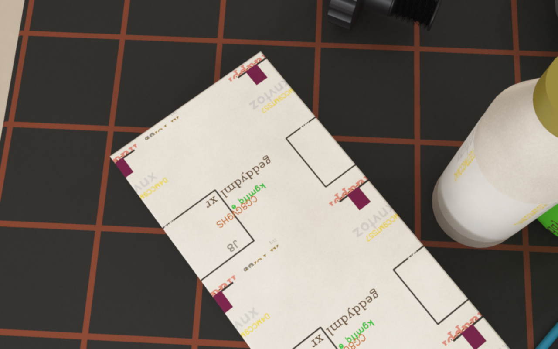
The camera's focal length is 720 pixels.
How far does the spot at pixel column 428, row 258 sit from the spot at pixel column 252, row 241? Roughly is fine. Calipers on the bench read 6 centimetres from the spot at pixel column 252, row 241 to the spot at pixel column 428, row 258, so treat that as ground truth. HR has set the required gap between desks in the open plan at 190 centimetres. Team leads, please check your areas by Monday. 6 centimetres.
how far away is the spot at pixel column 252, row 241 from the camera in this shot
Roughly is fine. 25 centimetres.
